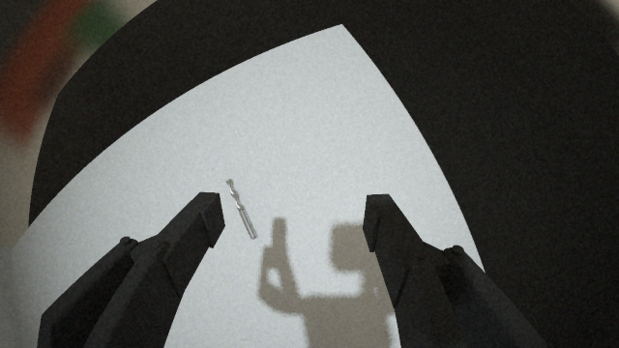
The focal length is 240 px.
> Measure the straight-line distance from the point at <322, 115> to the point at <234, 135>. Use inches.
Around 4.6 inches.
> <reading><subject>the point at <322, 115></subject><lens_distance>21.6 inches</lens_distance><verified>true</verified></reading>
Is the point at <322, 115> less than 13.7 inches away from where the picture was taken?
nope
